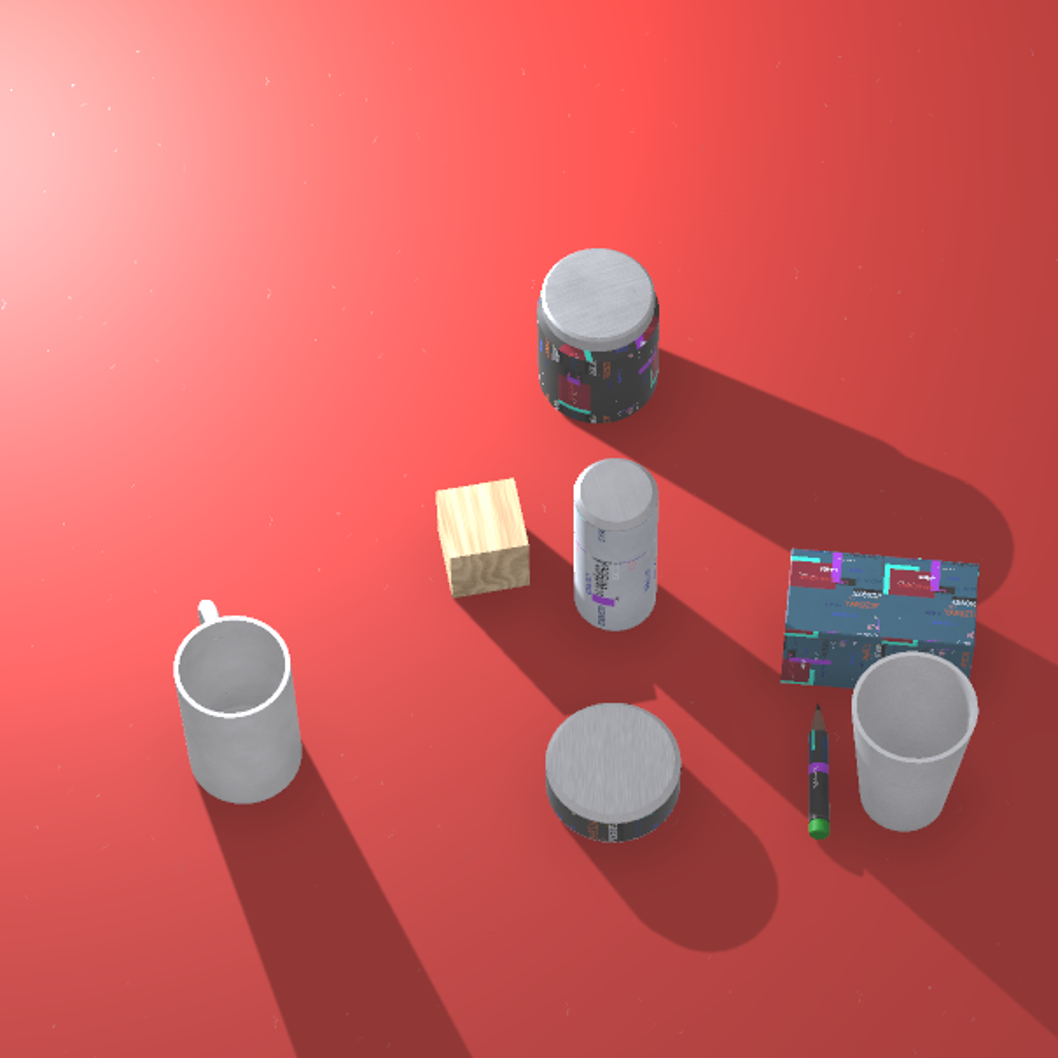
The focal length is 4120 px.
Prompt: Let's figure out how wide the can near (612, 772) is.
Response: 0.3 feet, roughly.

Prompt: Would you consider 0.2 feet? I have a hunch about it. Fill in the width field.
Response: Maybe 0.3 feet.

